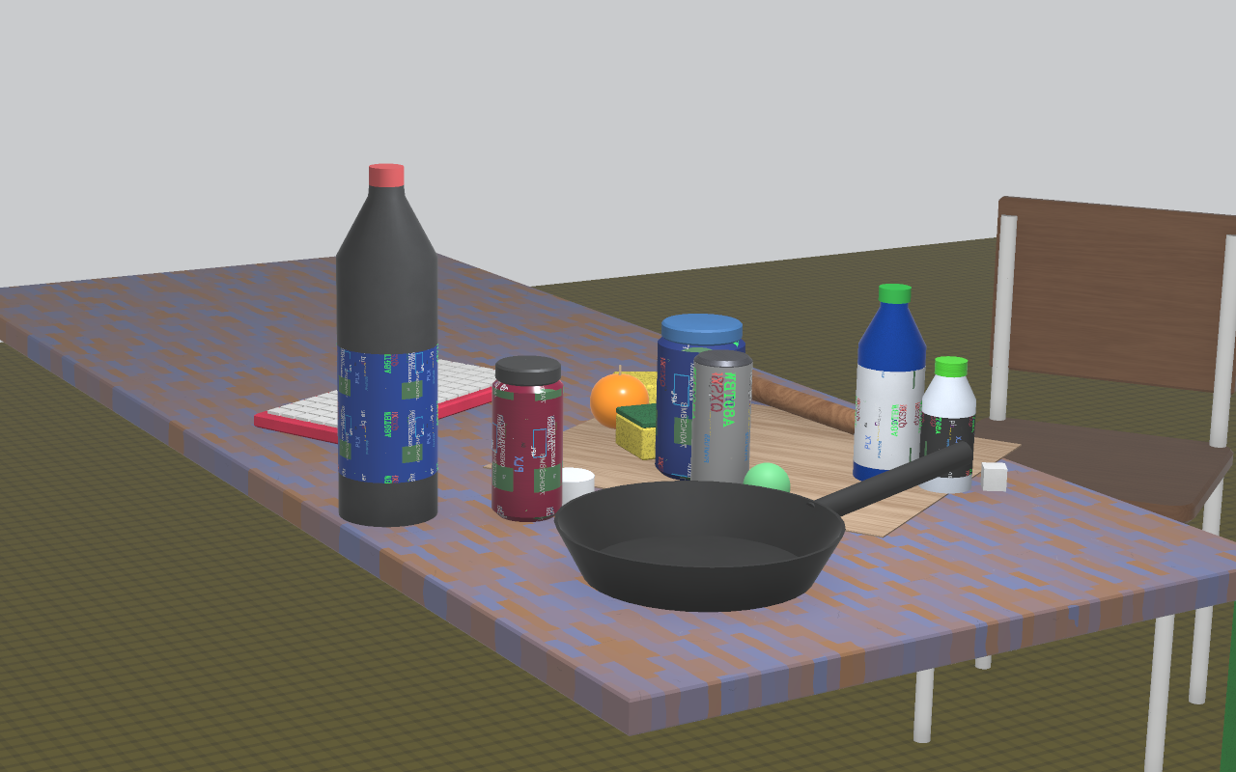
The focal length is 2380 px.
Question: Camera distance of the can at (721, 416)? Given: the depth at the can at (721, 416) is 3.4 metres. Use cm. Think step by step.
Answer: Depth ~ 340.0 cm (your figure)
No estimate is needed, so the answer is 340.0 cm.
